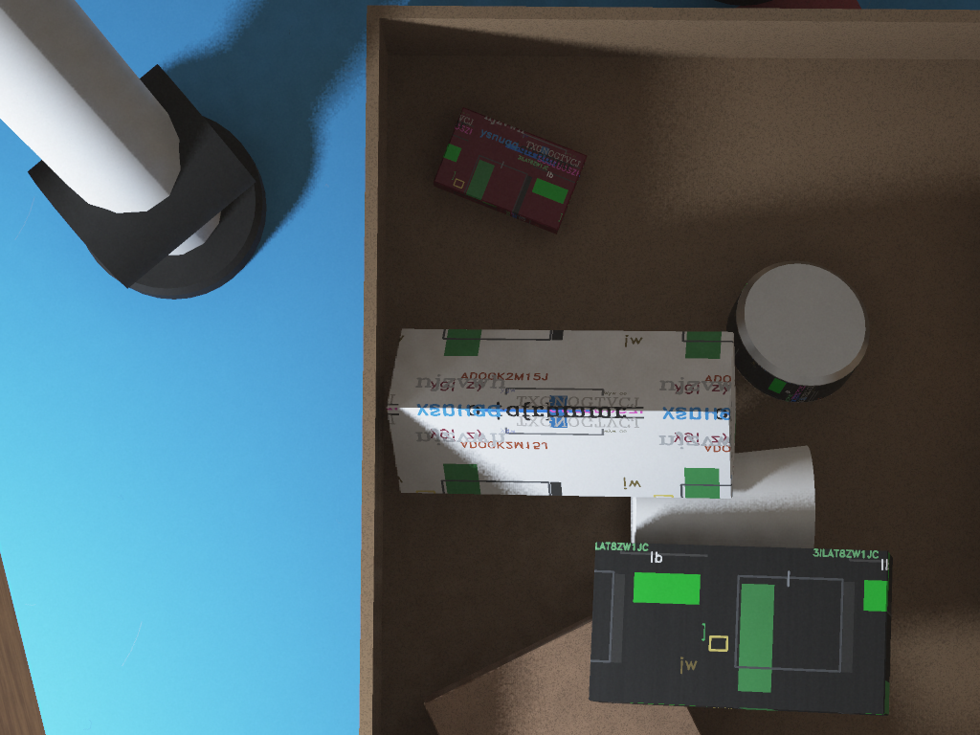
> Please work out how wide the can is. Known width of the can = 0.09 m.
0.09 m
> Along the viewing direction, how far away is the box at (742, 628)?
1.55 m
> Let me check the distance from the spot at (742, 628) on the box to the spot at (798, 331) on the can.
0.21 m
